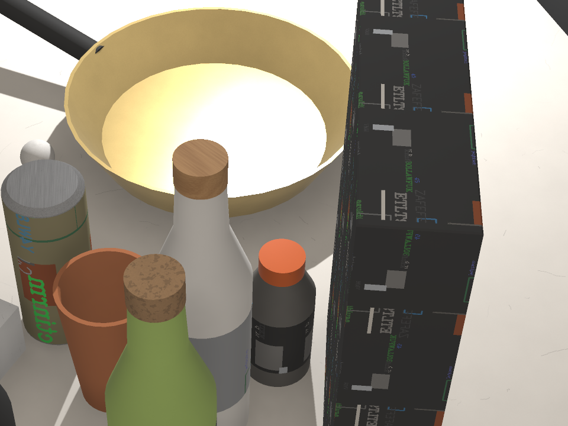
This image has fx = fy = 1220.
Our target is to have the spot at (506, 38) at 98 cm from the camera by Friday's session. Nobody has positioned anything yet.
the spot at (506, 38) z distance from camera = 112 cm.
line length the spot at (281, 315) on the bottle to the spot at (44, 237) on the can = 16 cm.
